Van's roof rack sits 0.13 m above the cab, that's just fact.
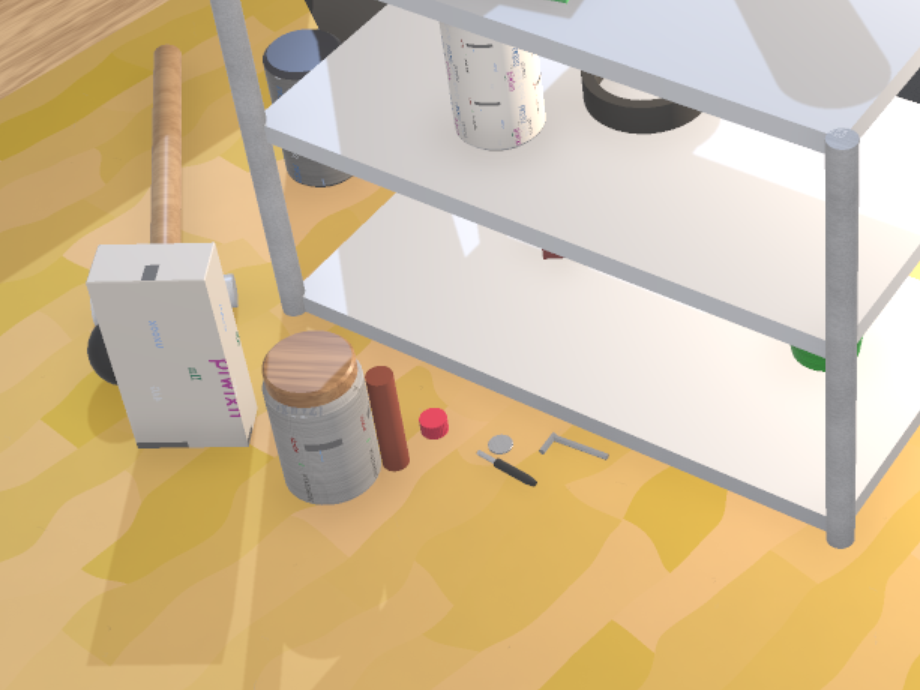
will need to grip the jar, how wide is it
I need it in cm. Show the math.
Distance ≈ 152.5 cm
Edges: (272, 430), (369, 405)
Span in the image = √((369 - 272)² + (430 - 405)²) = 100 px
Focal length ≈ 2180 px
Real span = distance · span in the image / focal length = 152.5 · 100 / 2180 = 7.0 cm
